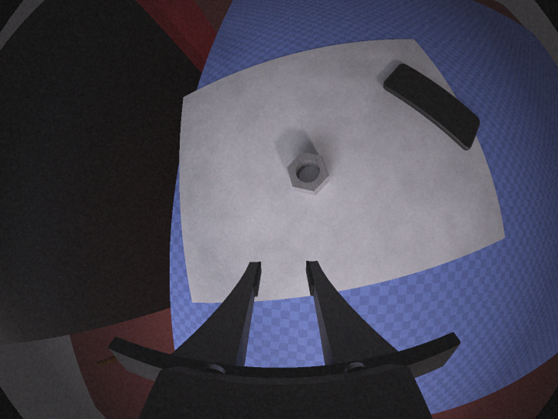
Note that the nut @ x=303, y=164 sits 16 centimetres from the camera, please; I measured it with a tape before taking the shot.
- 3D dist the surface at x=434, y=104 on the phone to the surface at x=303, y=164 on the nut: 14.5 centimetres.
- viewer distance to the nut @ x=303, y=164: 16 centimetres.
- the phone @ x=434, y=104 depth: 13.8 centimetres.
